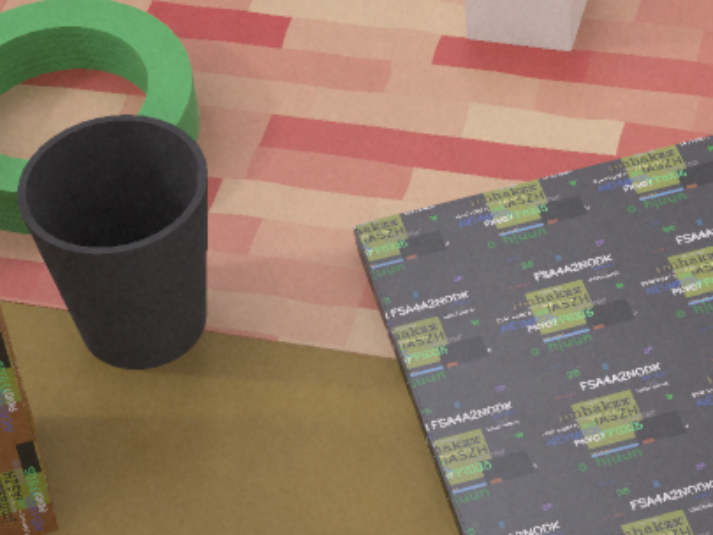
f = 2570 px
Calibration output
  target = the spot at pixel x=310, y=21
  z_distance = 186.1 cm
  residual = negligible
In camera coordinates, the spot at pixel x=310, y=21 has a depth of 186.1 cm.
